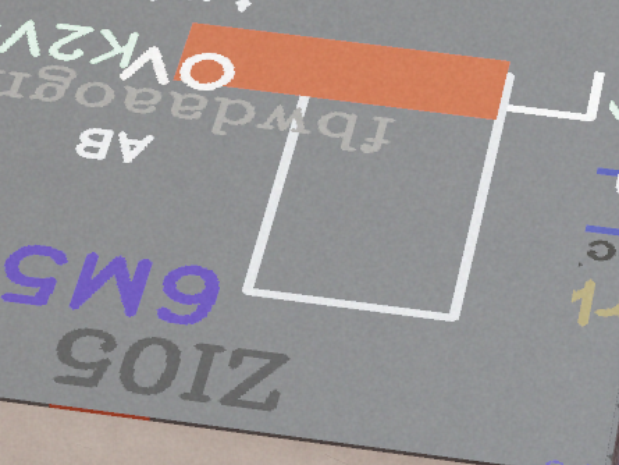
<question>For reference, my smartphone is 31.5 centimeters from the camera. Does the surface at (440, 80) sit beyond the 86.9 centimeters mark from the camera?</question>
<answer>no</answer>
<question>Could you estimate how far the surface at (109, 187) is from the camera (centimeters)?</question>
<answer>68.6</answer>
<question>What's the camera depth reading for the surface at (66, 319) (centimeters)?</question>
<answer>65.9</answer>
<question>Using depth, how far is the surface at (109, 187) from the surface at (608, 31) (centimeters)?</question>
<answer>11.1</answer>
